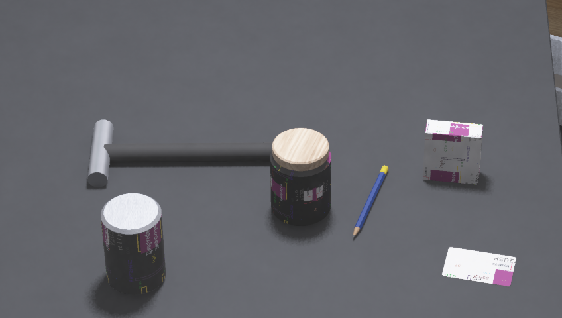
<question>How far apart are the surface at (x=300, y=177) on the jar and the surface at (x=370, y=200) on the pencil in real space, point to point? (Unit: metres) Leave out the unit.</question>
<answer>0.13</answer>
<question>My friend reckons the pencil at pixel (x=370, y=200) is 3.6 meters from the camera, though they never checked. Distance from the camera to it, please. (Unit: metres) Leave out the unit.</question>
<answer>2.39</answer>
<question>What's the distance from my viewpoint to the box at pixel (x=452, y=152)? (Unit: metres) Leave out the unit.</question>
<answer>2.4</answer>
